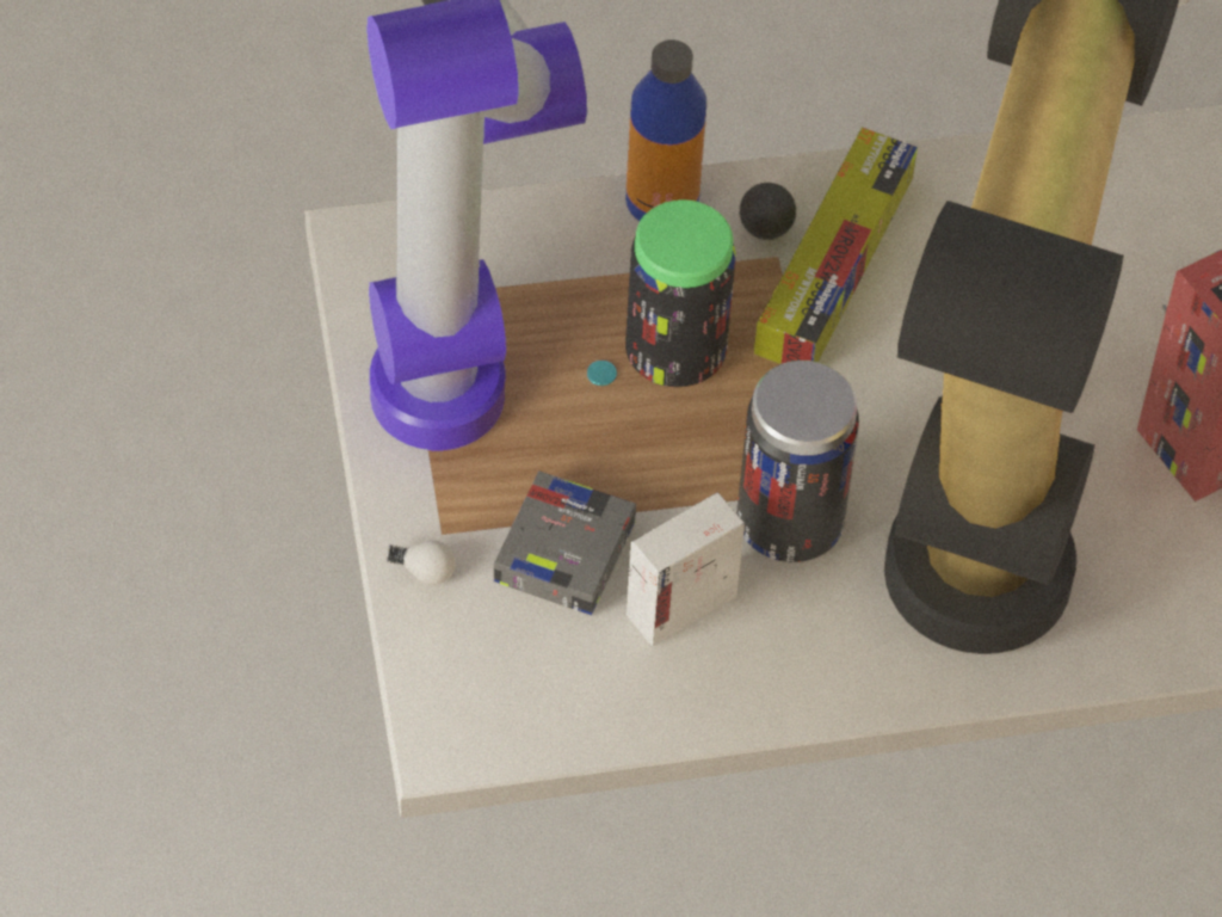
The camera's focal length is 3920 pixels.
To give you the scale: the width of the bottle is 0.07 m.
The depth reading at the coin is 3.65 m.
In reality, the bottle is 0.07 m wide.
